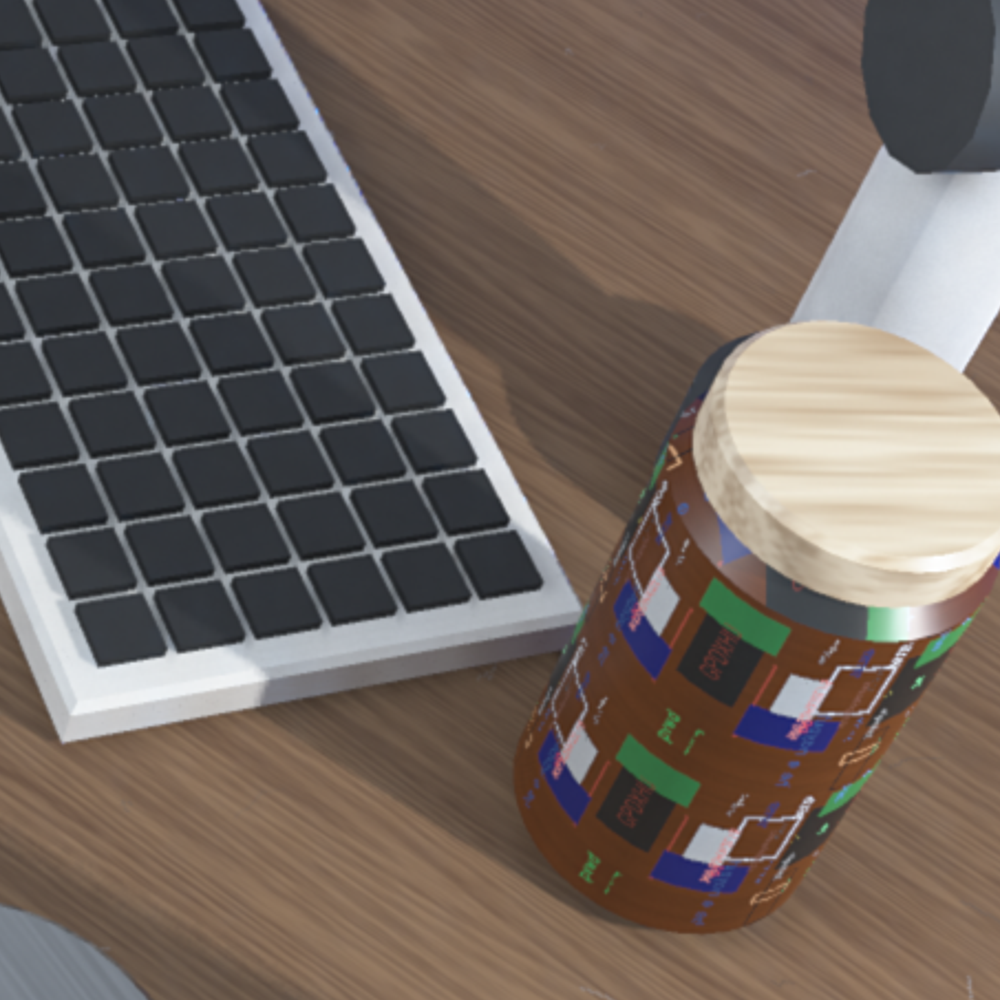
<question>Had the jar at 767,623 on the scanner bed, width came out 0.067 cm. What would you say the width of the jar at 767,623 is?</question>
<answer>About 6.8 cm, going by the photo. Is 0.067 cm a typo?</answer>
